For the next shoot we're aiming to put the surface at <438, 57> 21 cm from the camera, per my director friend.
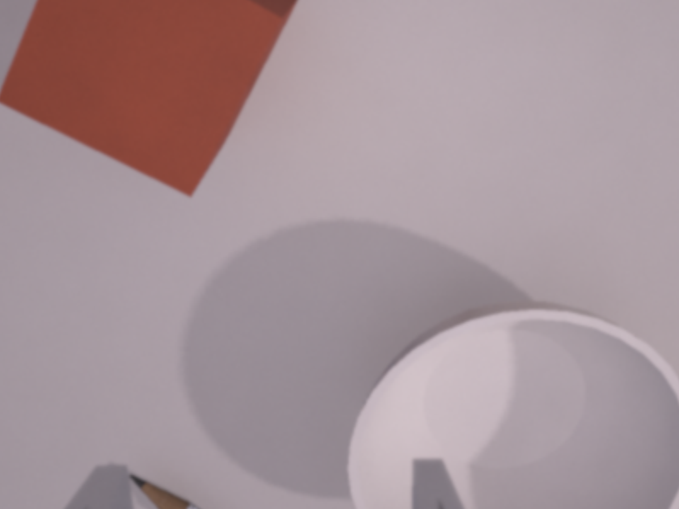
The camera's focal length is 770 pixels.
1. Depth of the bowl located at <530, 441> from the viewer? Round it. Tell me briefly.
Its depth is about 28 cm.
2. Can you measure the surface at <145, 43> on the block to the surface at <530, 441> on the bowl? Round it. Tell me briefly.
I get 19 cm.
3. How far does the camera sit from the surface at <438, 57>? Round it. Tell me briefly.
Approximately 22 cm.
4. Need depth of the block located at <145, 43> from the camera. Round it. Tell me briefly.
Estimated at 18 cm.
